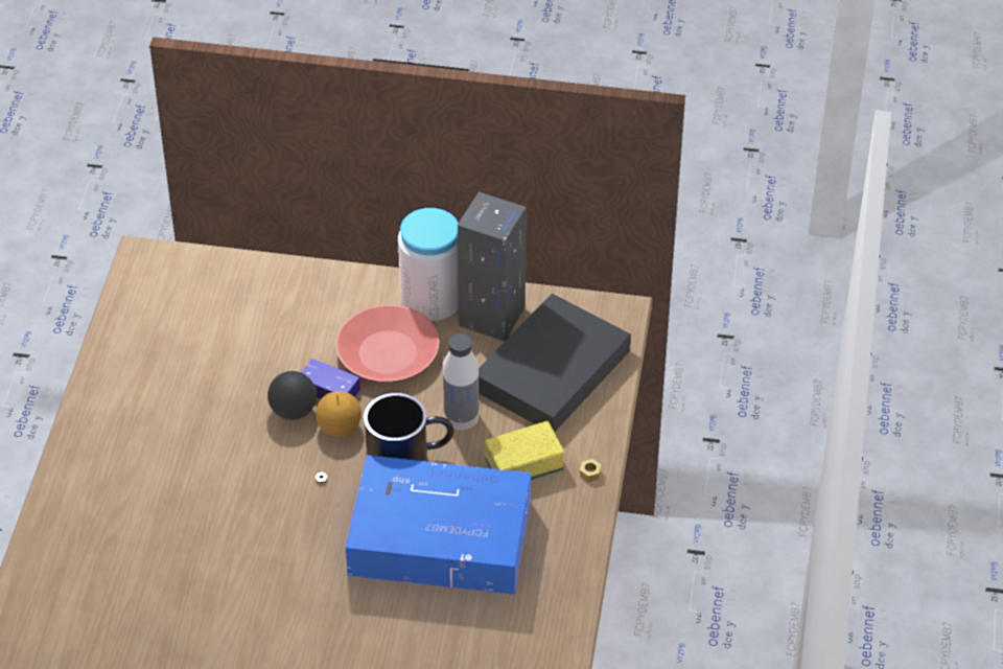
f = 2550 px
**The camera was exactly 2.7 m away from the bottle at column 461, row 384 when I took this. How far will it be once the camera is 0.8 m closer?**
1.9 m

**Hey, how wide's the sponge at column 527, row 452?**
roughly 0.05 m

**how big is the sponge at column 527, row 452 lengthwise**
roughly 0.08 m

